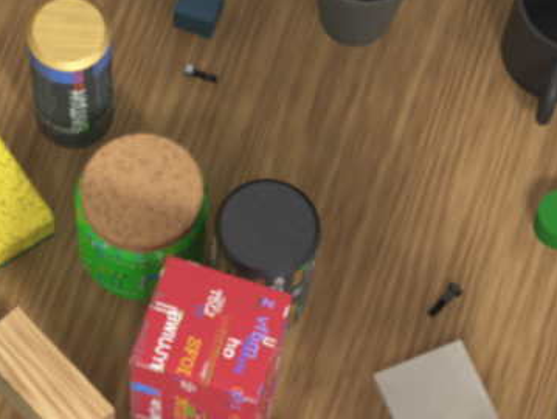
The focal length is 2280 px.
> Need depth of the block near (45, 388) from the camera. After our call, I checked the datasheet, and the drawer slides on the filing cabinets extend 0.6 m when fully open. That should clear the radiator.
1.42 m
